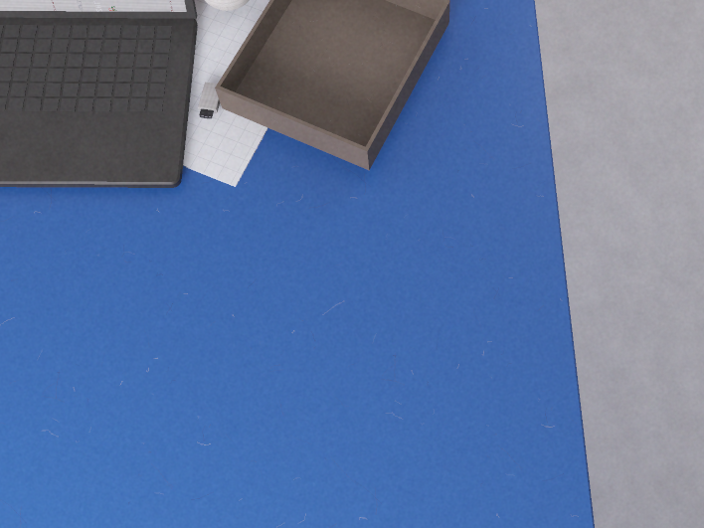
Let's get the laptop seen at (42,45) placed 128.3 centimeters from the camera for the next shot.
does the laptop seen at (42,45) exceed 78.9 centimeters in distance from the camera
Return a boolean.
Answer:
true
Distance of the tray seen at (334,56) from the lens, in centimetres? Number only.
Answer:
112.4
